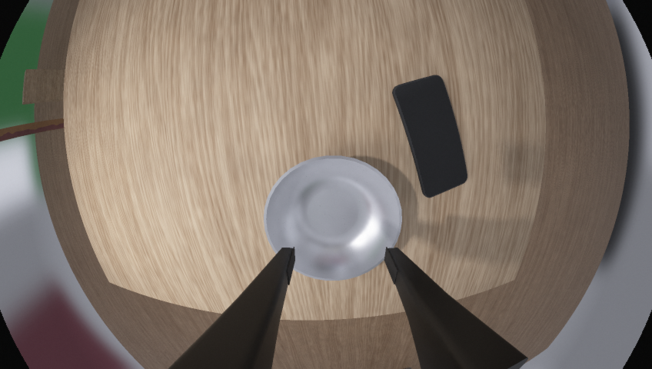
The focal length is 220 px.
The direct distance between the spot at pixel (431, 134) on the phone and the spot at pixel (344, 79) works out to 118 mm.
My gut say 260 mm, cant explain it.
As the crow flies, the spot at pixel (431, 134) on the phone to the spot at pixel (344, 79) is 118 mm.
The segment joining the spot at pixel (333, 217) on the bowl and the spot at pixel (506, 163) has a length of 266 mm.
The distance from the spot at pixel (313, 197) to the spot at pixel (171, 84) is 253 mm.
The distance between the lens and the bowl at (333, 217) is 263 mm.
